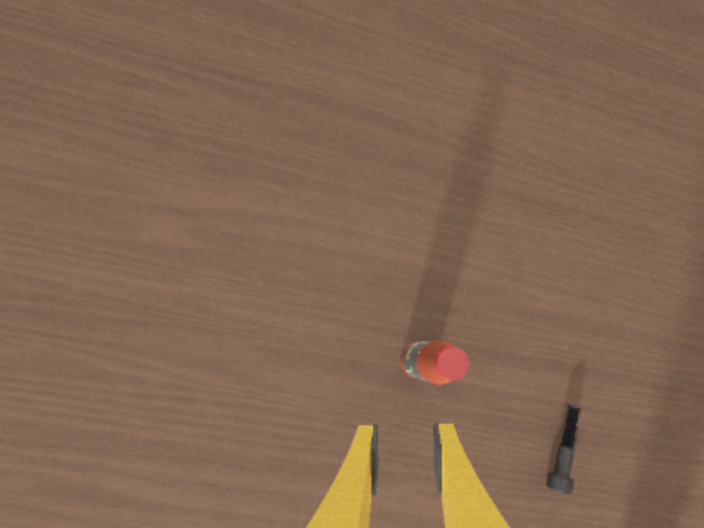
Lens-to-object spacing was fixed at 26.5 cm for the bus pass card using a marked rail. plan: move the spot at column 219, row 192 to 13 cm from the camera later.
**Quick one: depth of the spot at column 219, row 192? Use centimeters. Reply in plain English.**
In camera coordinates, the spot at column 219, row 192 has a depth of 57 cm.

